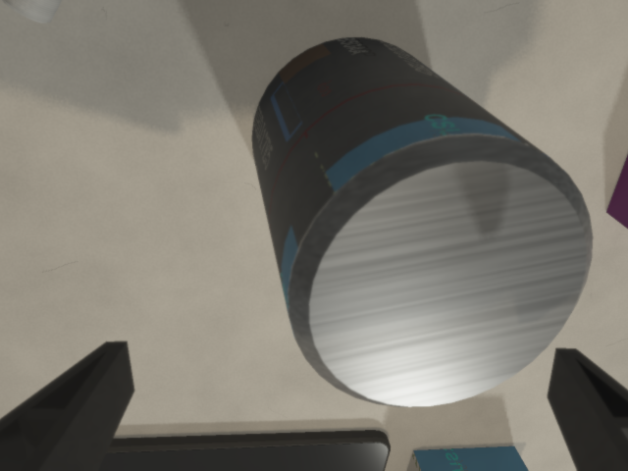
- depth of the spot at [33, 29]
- 19.8 cm
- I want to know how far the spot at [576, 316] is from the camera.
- 29.7 cm
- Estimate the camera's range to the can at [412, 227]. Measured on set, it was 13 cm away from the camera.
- 13 cm
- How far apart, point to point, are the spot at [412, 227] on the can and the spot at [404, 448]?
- 23.7 cm
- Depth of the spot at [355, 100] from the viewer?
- 15.8 cm
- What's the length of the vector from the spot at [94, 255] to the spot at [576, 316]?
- 23.3 cm
